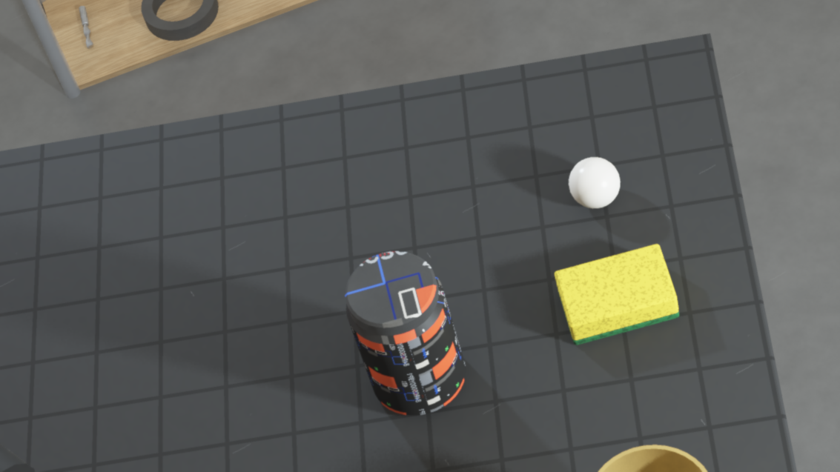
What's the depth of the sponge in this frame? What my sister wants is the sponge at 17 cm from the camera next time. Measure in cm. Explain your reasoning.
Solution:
Real size ≈ 8.7 cm
Endpoints: (563, 308), (670, 279)
Size in pixels = √((670 - 563)² + (308 - 279)²) = 111 px
Focal length ≈ 2280 px
Depth = focal length · real size / size in pixels = 2280 · 8.7 / 111 = 178.7 cm
